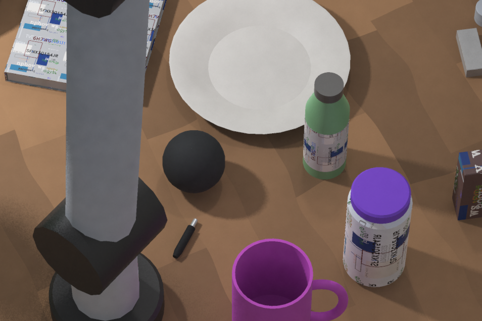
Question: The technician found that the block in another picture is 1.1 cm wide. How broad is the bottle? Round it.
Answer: roughly 4 cm

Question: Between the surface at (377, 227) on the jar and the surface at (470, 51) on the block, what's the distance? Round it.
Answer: The distance is about 33 cm.

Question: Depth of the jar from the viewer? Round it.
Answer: The jar sits about 229 cm away.

